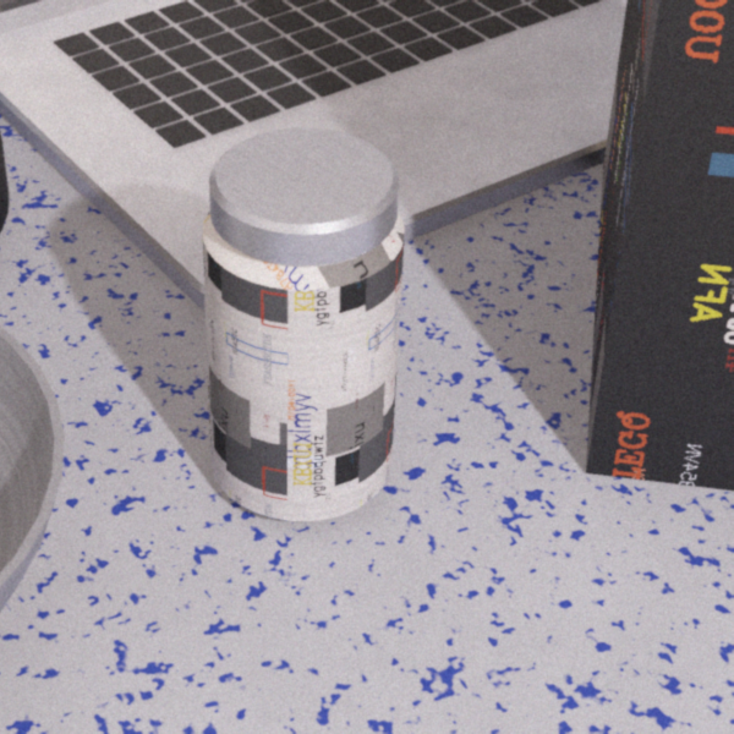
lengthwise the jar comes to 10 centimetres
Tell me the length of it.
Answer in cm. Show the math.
Physical span = 10.0 cm (from the question)
So the length is 10.0 cm.
